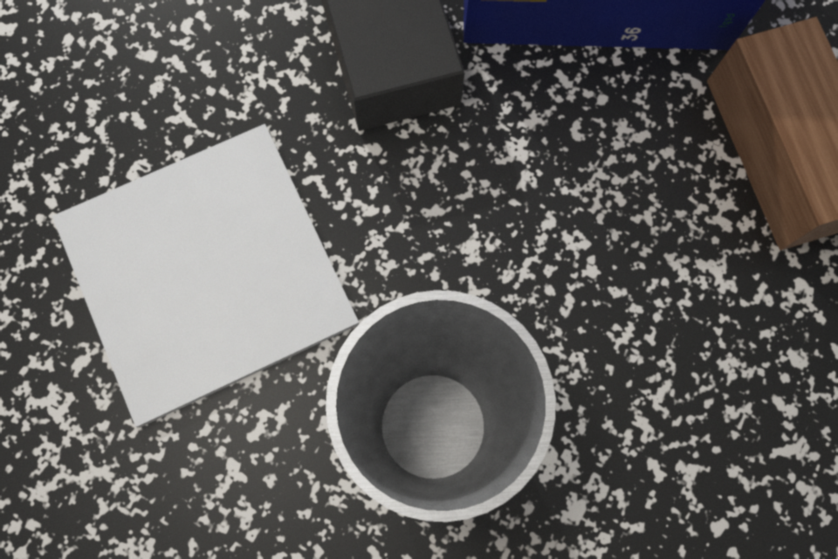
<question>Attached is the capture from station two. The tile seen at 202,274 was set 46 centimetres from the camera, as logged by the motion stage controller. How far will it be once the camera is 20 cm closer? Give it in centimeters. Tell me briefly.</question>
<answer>That would be 26 cm.</answer>
